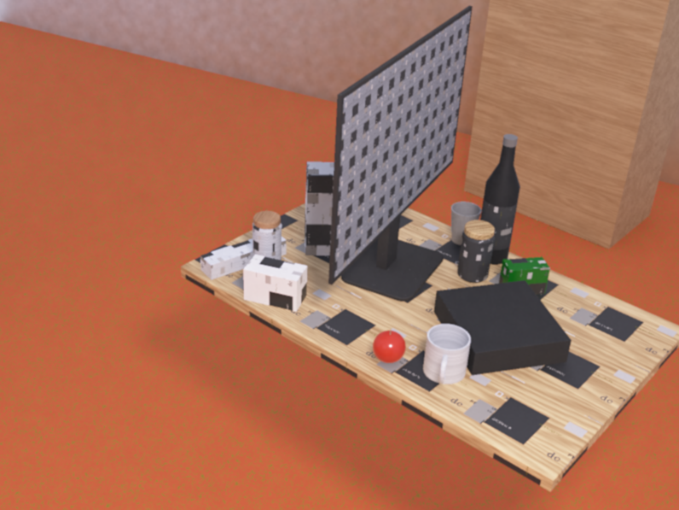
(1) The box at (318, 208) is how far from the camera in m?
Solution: 1.97
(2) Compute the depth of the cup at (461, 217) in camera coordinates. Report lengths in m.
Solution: 2.05
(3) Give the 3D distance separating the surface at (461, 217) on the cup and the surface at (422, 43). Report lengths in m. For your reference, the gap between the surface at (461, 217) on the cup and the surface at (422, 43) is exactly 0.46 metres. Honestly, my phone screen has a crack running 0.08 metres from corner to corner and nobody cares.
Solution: 0.46
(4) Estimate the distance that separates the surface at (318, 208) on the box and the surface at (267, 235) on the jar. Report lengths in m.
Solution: 0.15
